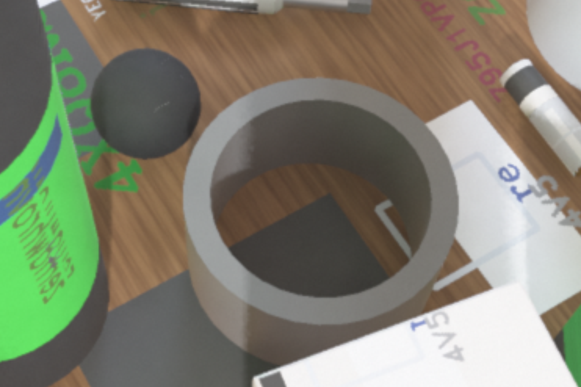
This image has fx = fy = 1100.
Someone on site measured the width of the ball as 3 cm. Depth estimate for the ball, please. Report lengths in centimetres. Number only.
30
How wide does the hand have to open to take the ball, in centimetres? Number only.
3
